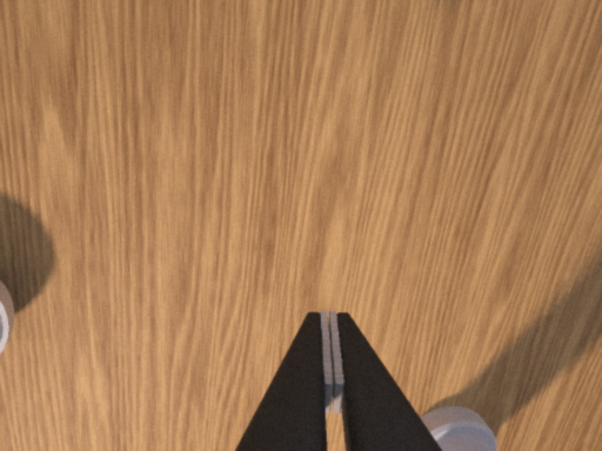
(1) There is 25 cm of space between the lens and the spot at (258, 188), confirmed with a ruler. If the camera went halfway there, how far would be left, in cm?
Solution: 12.5 cm.
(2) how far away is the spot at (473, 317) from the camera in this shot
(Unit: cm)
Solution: 31.1 cm.
